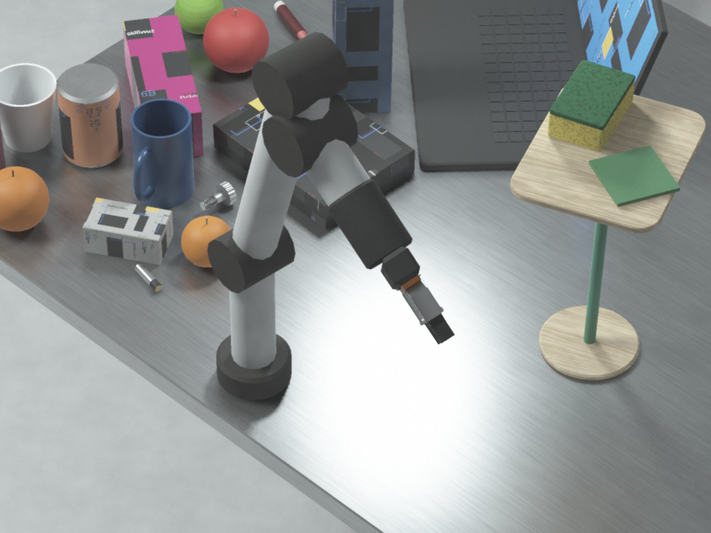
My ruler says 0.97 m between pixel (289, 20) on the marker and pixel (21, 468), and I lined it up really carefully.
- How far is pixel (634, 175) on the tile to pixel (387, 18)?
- 0.53 m
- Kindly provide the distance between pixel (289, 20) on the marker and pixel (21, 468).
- 0.97 m
